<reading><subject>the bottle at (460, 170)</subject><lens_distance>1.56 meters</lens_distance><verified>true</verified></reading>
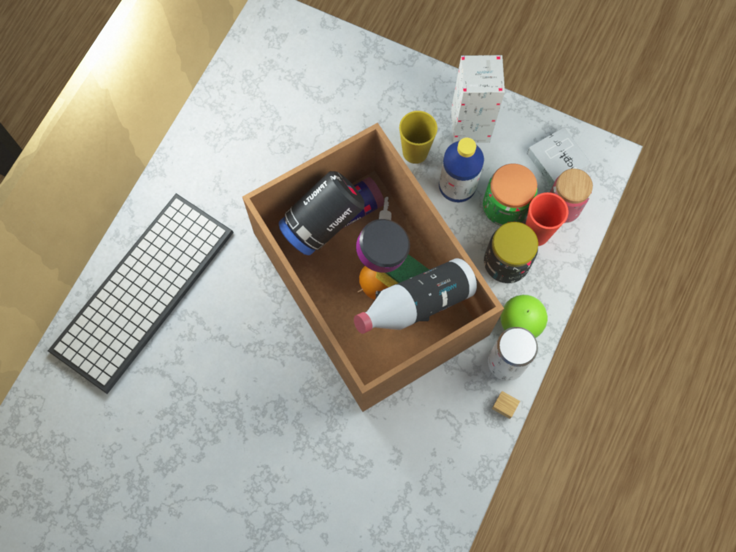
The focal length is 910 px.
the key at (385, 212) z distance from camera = 1.63 meters
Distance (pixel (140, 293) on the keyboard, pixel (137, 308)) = 0.03 meters
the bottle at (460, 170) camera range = 1.56 meters
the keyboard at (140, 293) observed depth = 1.6 meters
